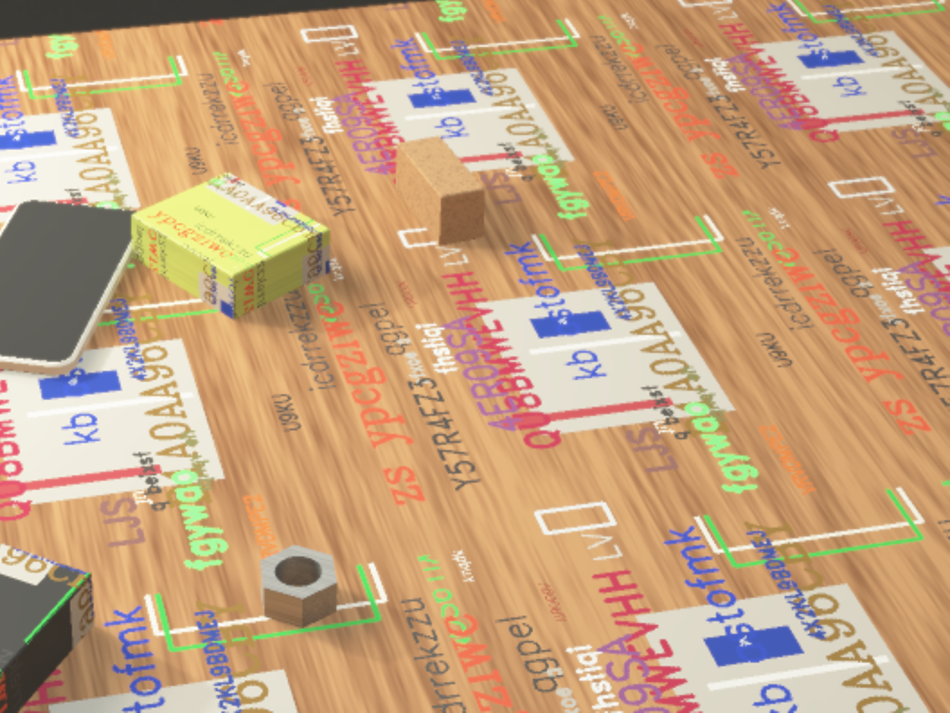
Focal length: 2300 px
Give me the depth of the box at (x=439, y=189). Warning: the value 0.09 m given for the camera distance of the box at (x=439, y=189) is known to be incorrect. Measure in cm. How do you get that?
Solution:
Physical size ~ 4.1 cm
Opposite edges: (412, 211), (467, 168)
Size in pixels = sqrt((467 - 412)**2 + (211 - 168)**2) = 70 px
Depth = focal length * physical size / size in pixels = 2300 * 4.1 / 70 = 134.7 cm
